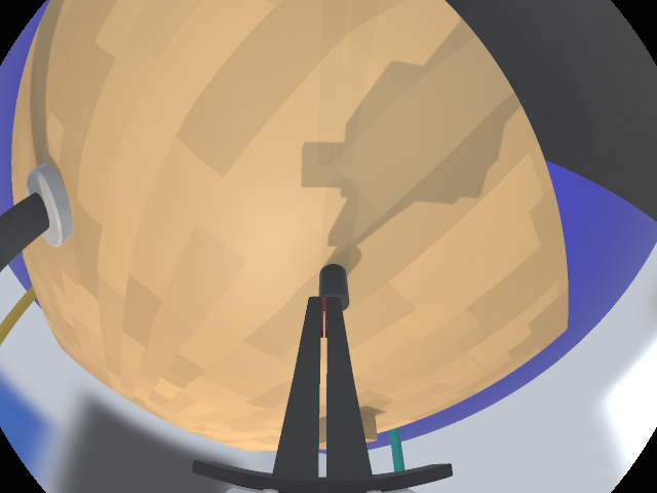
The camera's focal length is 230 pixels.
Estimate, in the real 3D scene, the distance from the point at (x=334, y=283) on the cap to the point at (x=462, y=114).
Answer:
126 millimetres.
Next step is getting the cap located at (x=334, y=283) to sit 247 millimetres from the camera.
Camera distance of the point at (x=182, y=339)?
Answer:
210 millimetres.
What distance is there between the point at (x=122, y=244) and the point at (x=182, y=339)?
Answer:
124 millimetres.
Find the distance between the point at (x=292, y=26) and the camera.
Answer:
80 millimetres.
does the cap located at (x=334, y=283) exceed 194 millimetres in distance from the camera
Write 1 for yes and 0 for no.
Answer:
0
